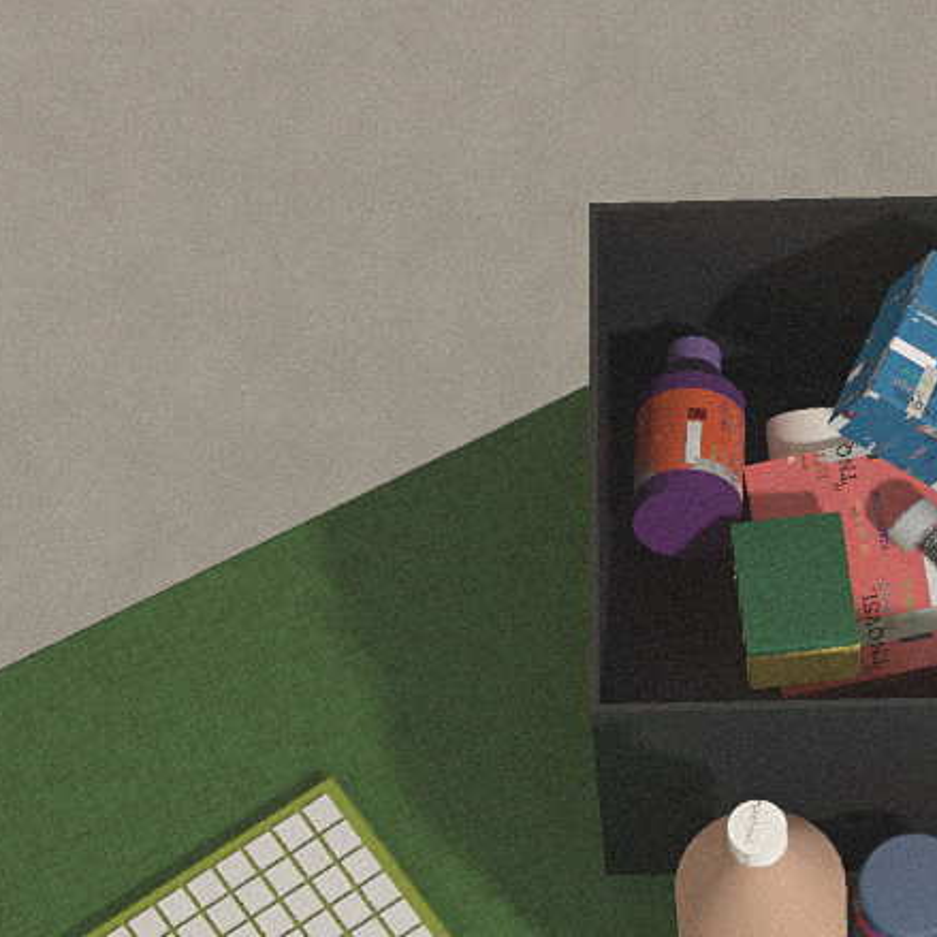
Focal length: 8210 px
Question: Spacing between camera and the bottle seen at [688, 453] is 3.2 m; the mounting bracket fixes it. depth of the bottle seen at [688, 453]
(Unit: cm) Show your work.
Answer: Distance from the camera = 320.0 cm (as stated)
No estimate is needed, so the answer is 320.0 cm.
